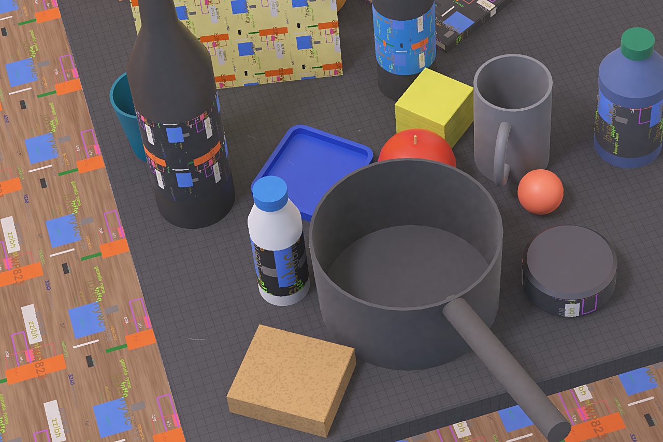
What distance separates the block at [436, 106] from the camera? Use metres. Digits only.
1.65
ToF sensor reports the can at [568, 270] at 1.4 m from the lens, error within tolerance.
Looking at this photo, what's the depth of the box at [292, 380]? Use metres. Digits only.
1.36
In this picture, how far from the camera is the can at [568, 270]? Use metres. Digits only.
1.4
